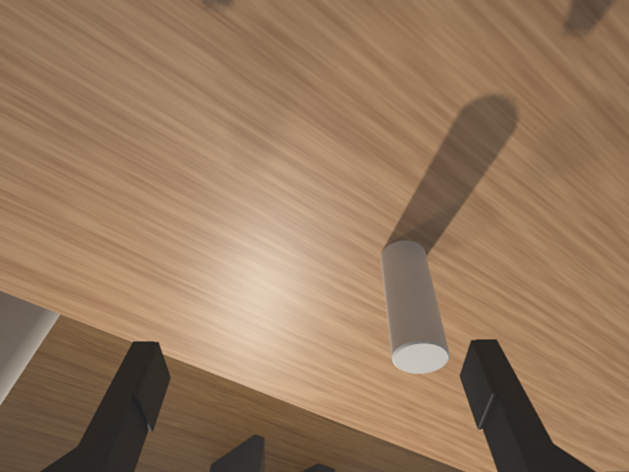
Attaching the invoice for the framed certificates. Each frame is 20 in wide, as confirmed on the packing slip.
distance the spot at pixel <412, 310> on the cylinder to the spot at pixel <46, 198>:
7 in
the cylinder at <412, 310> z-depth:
6.6 in
